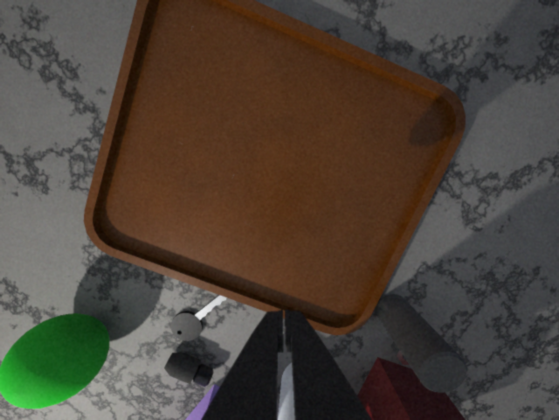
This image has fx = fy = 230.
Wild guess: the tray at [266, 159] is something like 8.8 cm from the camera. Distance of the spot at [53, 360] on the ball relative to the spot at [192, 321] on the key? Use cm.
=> About 8.3 cm
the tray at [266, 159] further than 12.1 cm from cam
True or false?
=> True
